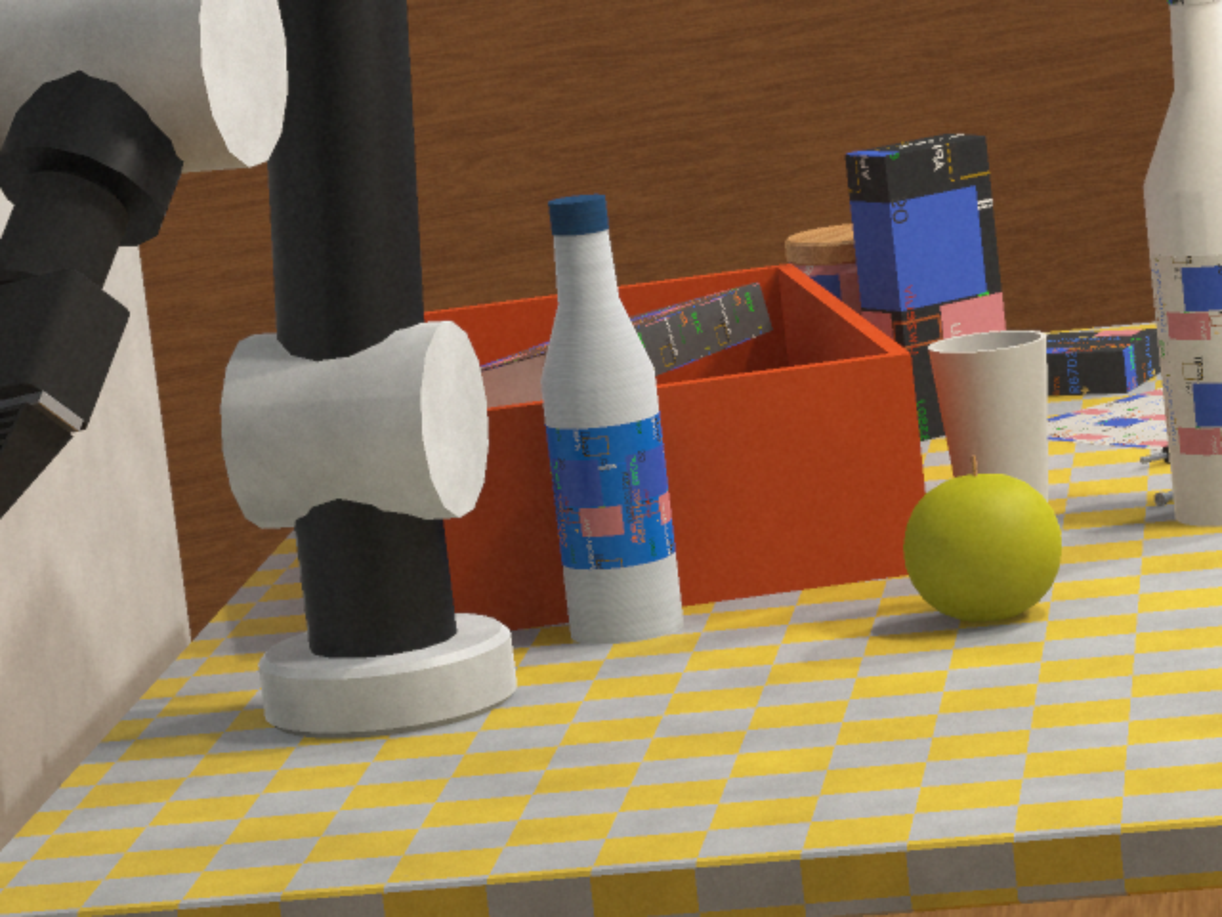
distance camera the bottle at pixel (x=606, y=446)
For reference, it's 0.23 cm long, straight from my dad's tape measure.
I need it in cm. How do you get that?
0.23 cm can't be right, so I'll go by the picture.
True span ≈ 23.5 cm
Edges: (576, 195), (628, 641)
Apparent span = sqrt((628 - 576)^2 + (641 - 195)^2) = 449 px
Focal length ≈ 4930 px
Distance from the camera = focal length * true span / apparent span = 4930 * 23.5 / 449 = 258.0 cm
